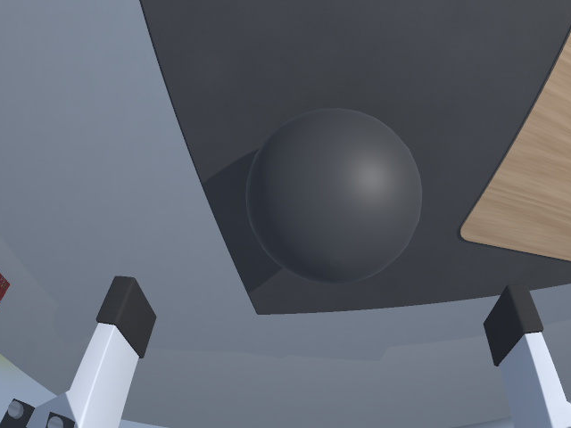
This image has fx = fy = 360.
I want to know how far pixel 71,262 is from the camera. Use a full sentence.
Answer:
Pixel 71,262 has a depth from the camera of 1.769 metres.
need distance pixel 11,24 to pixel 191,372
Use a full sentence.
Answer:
Taking depth into account, pixel 11,24 and pixel 191,372 are 2.524 metres apart.
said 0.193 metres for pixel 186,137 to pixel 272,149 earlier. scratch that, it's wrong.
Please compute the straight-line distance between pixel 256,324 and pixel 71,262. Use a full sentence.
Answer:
From pixel 256,324 to pixel 71,262 it is 1.095 metres.
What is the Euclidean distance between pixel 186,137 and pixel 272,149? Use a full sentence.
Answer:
As the crow flies, pixel 186,137 to pixel 272,149 is 0.064 metres.
